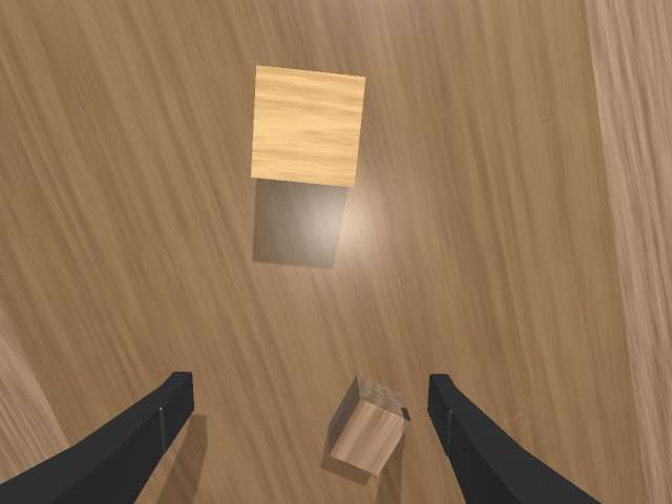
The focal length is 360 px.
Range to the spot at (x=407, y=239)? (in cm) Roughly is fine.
~19 cm
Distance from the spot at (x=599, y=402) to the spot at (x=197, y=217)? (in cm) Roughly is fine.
~25 cm
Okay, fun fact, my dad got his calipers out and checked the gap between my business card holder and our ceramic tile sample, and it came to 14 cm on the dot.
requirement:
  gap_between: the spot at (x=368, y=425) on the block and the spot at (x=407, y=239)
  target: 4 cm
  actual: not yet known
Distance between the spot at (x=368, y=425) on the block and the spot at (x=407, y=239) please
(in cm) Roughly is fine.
~10 cm
